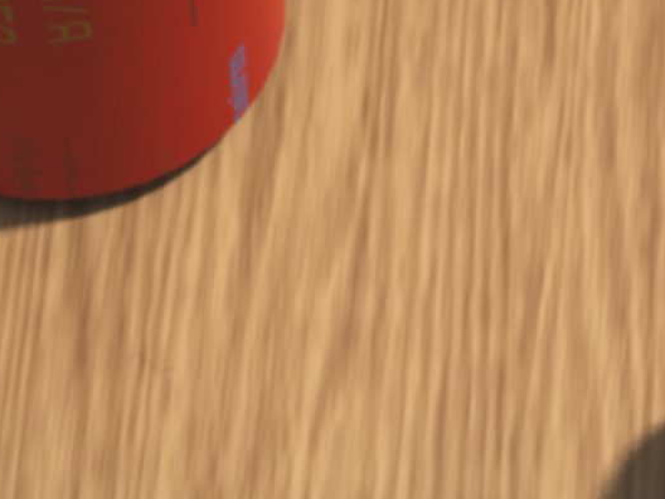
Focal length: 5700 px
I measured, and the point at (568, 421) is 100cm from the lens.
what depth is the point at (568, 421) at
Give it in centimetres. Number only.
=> 100
